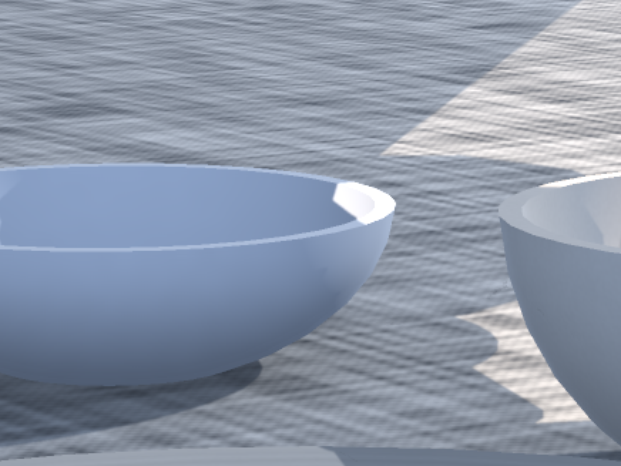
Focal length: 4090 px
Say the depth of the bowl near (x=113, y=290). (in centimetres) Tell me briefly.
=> That's 56.6cm.
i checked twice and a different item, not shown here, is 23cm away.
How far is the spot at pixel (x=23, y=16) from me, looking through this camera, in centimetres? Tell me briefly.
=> About 107.1cm from the camera.
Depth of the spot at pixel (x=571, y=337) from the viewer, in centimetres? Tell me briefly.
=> About 50.4cm.
